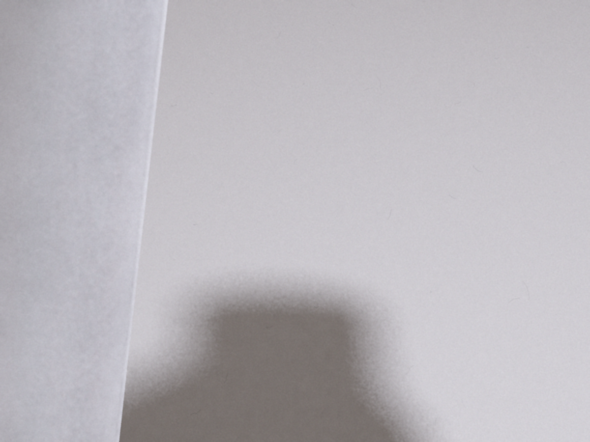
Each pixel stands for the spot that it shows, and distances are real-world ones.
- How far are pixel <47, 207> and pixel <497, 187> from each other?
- Going straight from pixel <47, 207> to pixel <497, 187> covers 33.4in.
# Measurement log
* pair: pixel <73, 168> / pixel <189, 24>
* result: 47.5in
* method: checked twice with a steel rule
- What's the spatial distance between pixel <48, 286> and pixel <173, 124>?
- A straight line from pixel <48, 286> to pixel <173, 124> would be 38.2in long.
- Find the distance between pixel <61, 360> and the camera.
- In camera coordinates, pixel <61, 360> has a depth of 18.4in.
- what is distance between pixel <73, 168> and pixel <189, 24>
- Going straight from pixel <73, 168> to pixel <189, 24> covers 47.5in.
